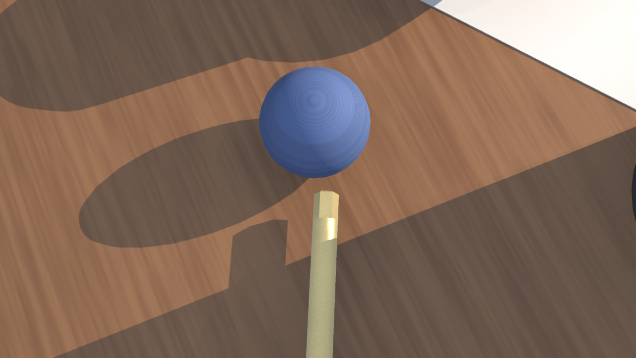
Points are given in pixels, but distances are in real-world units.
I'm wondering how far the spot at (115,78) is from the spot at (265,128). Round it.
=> Roughly 8 cm.
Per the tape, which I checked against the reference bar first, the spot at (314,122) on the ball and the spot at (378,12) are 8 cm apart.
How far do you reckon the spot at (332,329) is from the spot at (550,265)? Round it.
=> It comes to 9 cm.
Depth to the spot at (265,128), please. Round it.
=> 23 cm from the camera.
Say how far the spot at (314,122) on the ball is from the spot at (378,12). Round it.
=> According to the information above, 8 cm.
